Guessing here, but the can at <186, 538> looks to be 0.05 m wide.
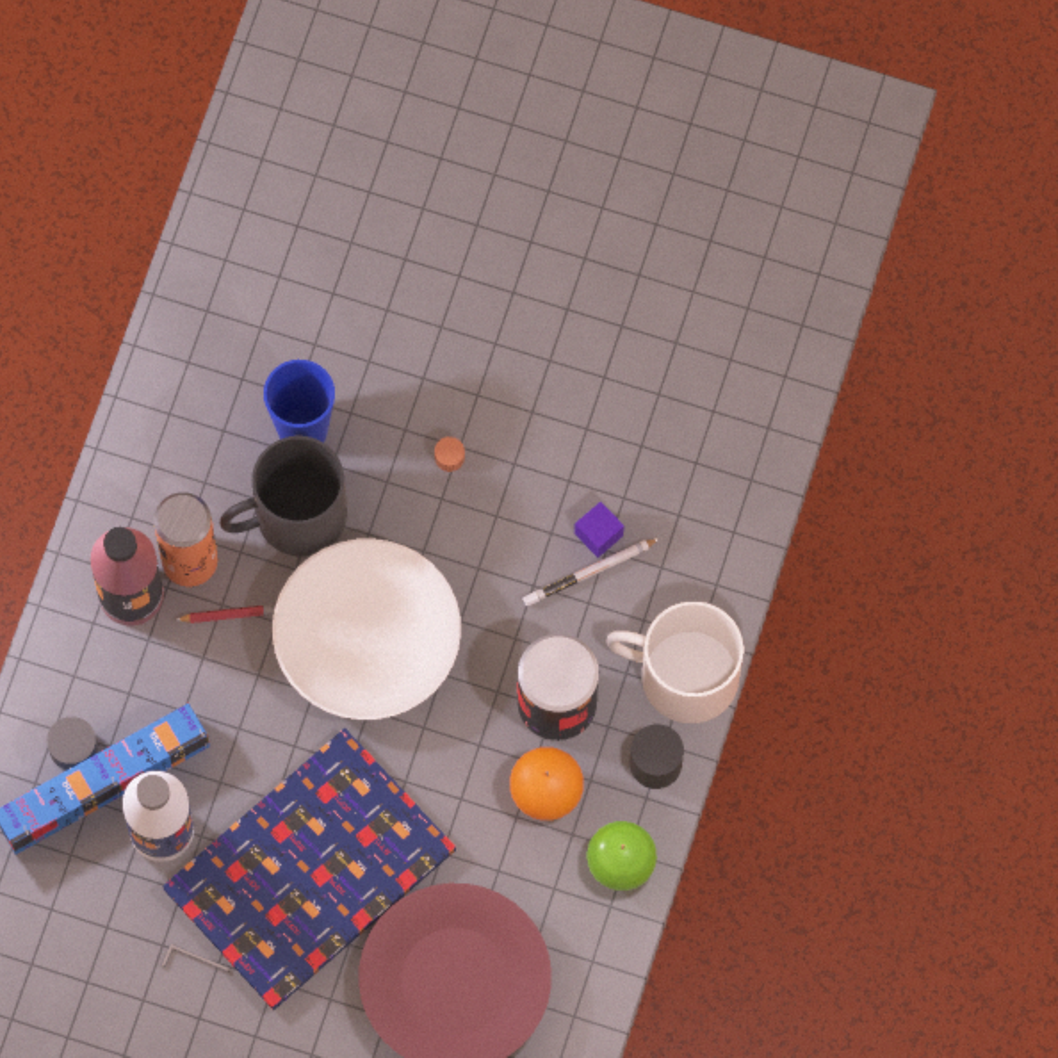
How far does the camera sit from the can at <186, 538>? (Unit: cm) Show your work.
Physical size ≈ 4.9 cm
Endpoints: (159, 544), (212, 534)
Size in pixels = √((212 - 159)² + (544 - 534)²) = 54 px
Focal length ≈ 5600 px
Distance from the camera = focal length · physical size / size in pixels = 5600 · 4.9 / 54 = 508.1 cm
